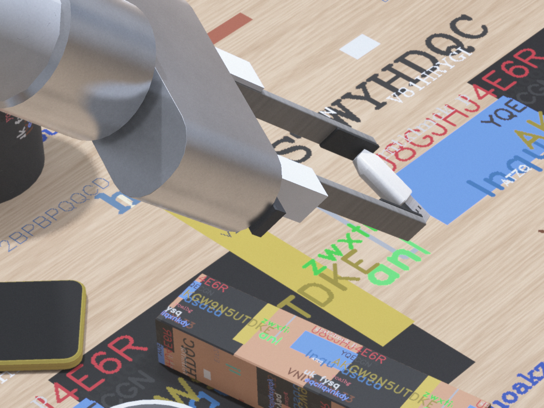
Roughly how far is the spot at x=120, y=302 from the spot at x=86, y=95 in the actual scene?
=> about 626 mm
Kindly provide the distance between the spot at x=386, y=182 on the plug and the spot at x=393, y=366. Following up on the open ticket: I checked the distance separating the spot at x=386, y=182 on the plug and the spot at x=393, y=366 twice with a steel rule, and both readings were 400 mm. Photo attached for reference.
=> 400 mm
